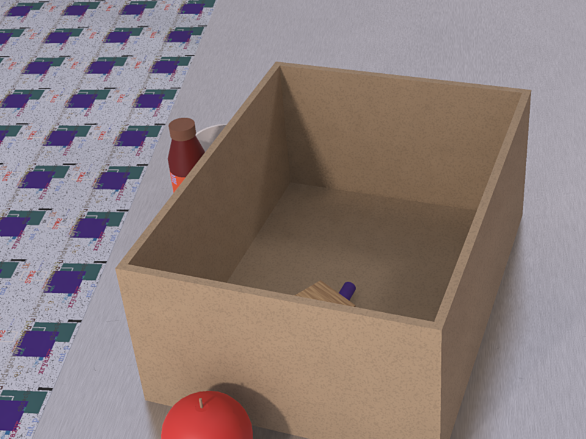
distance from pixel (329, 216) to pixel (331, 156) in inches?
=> ~3in
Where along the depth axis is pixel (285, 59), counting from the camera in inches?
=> ~63in
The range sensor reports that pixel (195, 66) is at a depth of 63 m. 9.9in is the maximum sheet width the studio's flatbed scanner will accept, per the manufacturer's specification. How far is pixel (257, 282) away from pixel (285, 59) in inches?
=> ~21in
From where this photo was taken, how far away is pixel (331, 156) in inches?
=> ~50.3in
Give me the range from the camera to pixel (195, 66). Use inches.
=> Roughly 63.1in. The 63 m figure must have the wrong number or unit.
